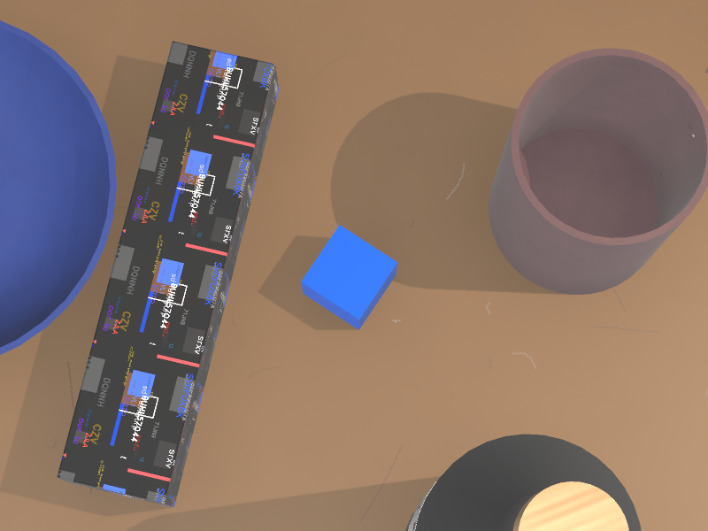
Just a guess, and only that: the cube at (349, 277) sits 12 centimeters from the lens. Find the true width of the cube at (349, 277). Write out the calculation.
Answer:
Distance ≈ 74.1 cm
Edge pixels: (318, 256), (379, 297)
Size in the image = √((379 − 318)² + (297 − 256)²) = 73 px
Focal length ≈ 1680 px
Actual size = distance × size in the image / focal length = 74.1 × 73 / 1680 = 3.2 cm
